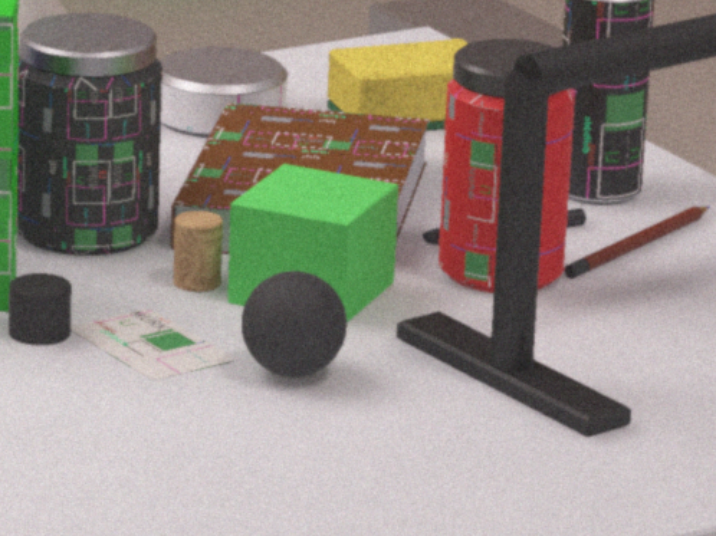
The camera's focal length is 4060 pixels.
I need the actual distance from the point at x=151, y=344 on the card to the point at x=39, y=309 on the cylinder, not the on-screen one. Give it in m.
approx. 0.06 metres
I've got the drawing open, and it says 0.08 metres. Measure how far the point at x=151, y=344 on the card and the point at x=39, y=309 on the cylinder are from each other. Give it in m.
0.08 metres
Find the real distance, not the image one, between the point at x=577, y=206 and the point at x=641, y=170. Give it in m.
approx. 0.06 metres
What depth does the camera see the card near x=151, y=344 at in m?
approx. 2.74 metres
